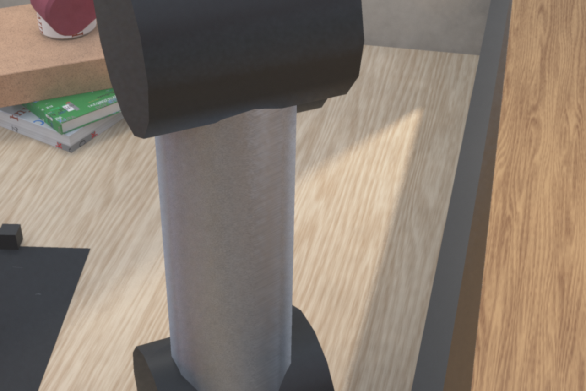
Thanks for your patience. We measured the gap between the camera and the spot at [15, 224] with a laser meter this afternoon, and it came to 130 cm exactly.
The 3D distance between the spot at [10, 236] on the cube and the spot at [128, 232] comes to 13.9 cm.
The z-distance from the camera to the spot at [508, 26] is 161.8 cm.
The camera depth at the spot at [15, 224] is 130 cm.
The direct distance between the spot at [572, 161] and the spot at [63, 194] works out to 208.3 cm.
